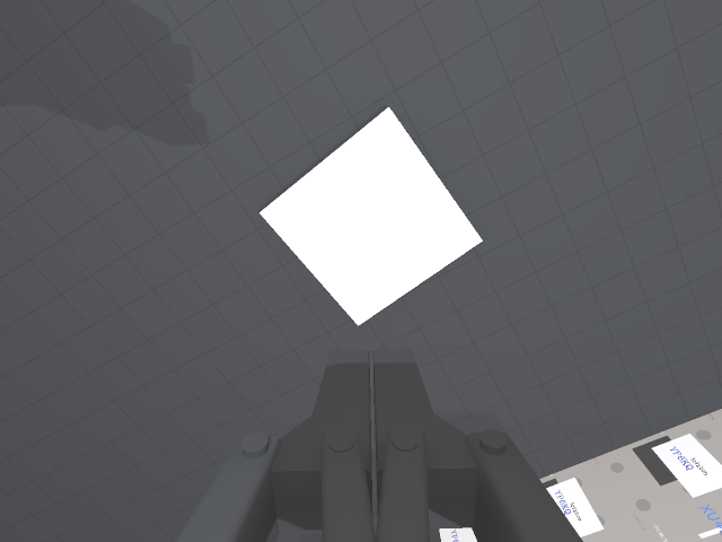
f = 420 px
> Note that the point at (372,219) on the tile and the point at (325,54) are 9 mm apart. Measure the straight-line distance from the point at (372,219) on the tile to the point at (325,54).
I think there's been a mix-up: it looks like 9 cm, not 9 mm.
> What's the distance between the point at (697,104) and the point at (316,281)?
23.2 cm.
